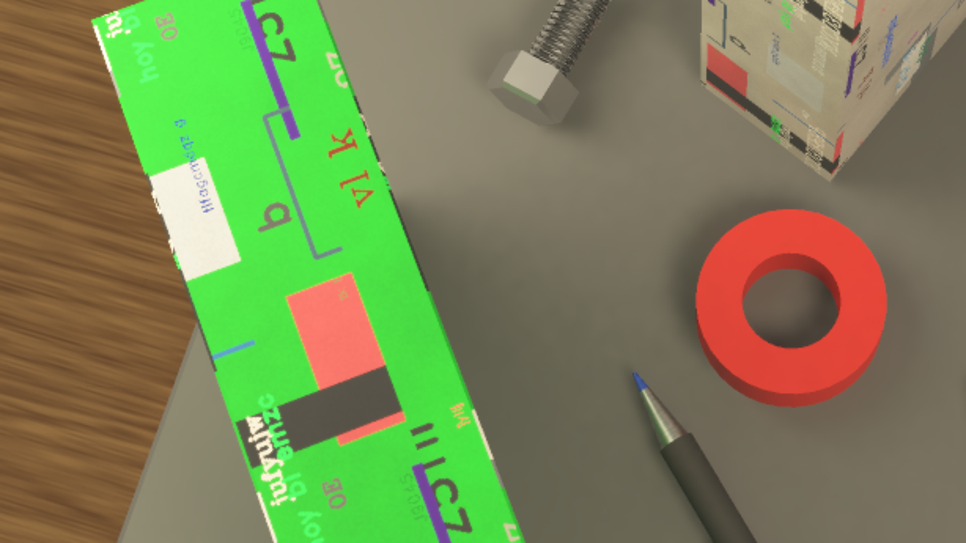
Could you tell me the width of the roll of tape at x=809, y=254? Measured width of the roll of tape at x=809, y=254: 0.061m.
0.061m.
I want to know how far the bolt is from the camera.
~0.982m.
